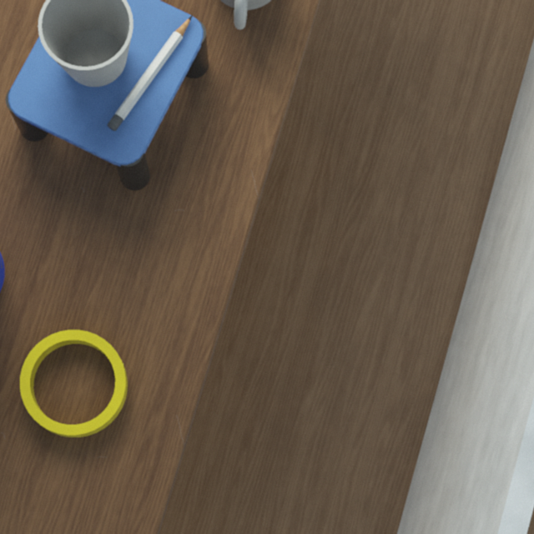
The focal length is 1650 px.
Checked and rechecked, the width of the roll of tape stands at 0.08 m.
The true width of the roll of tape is 0.08 m.
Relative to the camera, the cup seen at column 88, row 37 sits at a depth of 1.21 m.
